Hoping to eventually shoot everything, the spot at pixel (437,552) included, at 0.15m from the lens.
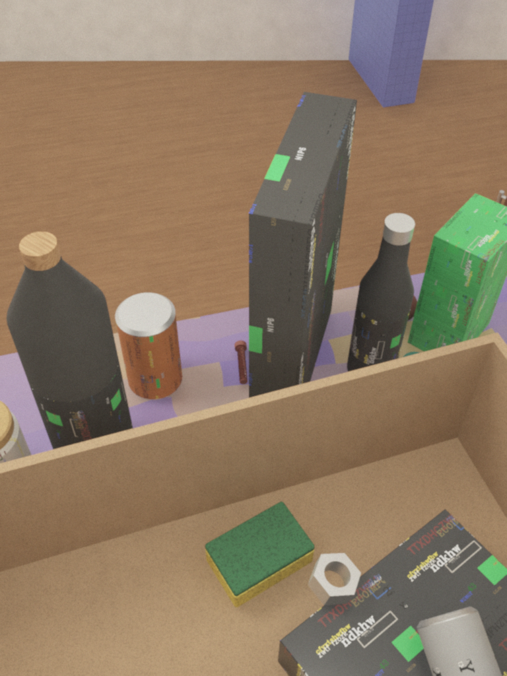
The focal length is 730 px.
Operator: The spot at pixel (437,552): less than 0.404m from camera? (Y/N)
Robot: N
